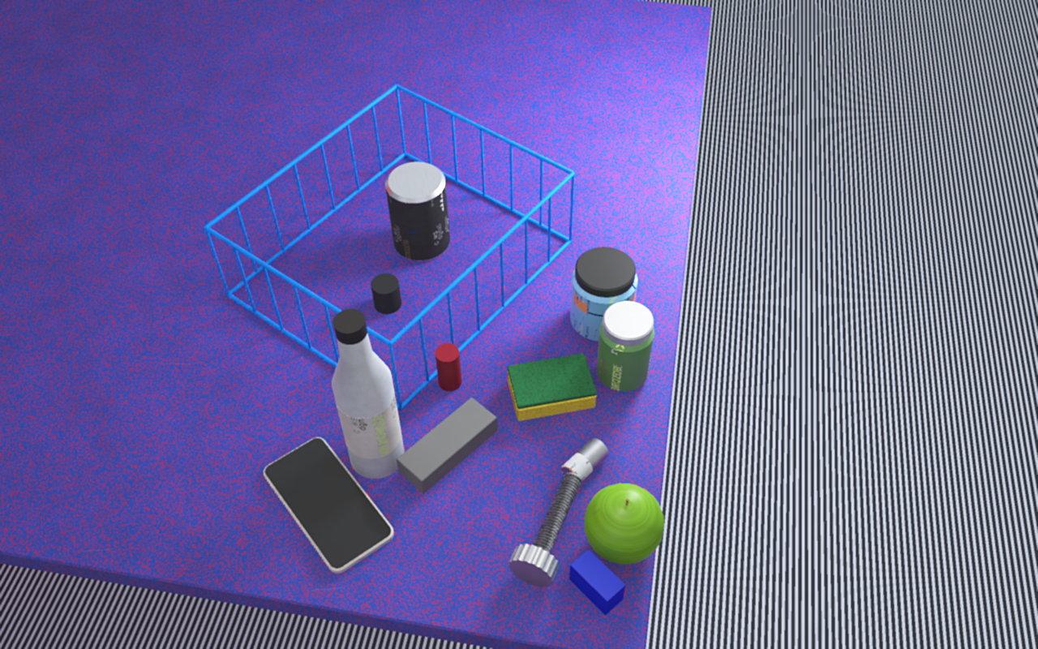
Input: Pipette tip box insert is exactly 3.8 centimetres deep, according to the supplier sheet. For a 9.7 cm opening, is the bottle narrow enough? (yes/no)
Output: Yes
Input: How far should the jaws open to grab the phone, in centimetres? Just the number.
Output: 7.5
